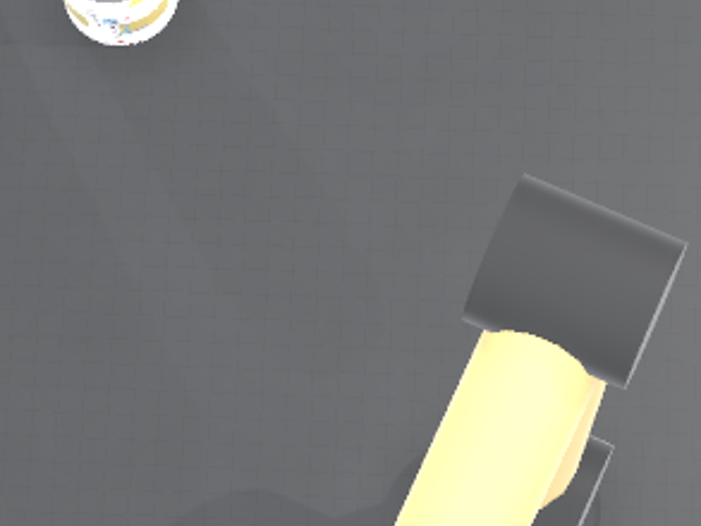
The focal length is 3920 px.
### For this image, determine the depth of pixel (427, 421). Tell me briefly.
About 9.4 feet from the camera.

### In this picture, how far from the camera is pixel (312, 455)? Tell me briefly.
The camera is 9.4 feet from pixel (312, 455).

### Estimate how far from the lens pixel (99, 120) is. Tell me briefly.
Its depth is about 9.6 feet.

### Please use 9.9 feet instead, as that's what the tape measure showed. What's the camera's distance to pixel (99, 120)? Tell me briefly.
The camera is 9.9 feet from pixel (99, 120).

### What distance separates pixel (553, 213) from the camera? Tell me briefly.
Depth: 8 feet.

